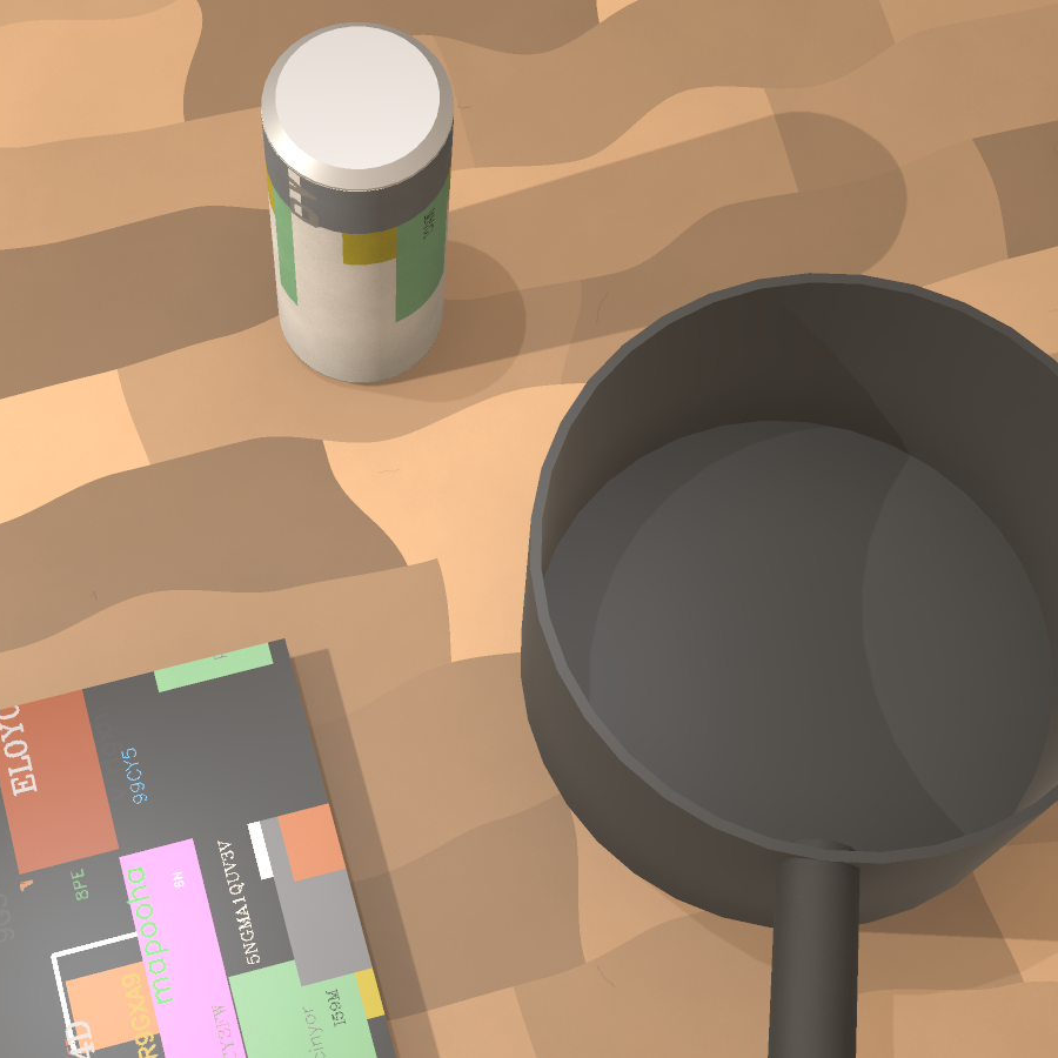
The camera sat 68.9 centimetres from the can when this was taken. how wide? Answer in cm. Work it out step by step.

Depth ≈ 68.9 cm, as given
Opposite edges: (269, 202), (448, 202)
Span in the image = 448 - 269 = 179 px
Focal length ≈ 2420 px
Real span = depth * span in the image / focal length = 68.9 * 179 / 2420 = 5.1 cm
